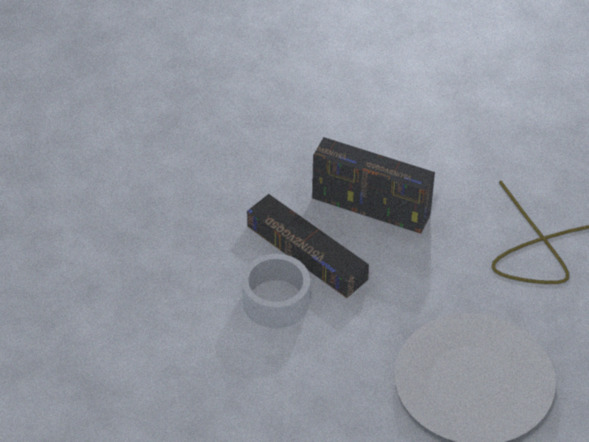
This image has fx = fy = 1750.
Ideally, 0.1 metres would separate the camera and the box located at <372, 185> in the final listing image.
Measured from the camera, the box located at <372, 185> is 2.5 metres away.
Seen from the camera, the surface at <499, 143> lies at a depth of 2.7 metres.
